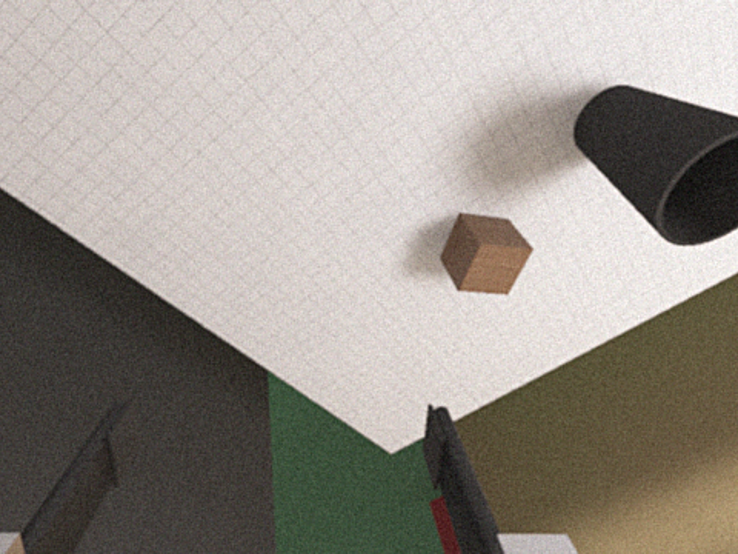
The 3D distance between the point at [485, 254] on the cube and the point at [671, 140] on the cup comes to 118 mm.
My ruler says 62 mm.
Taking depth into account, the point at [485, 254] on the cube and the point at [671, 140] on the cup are 62 mm apart.
